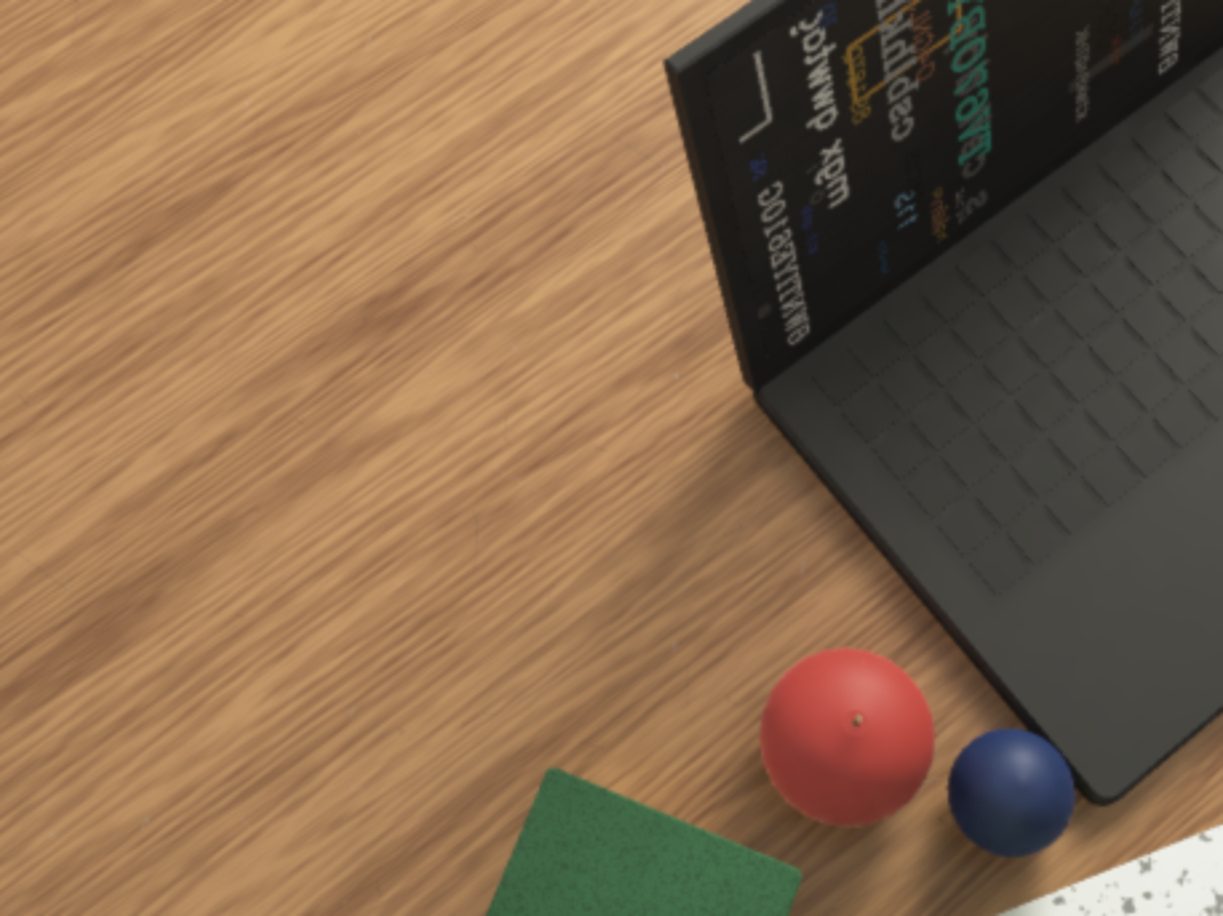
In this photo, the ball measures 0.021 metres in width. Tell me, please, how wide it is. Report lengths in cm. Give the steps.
Real span = 2.1 cm (your figure)
Answer: 2.1 cm
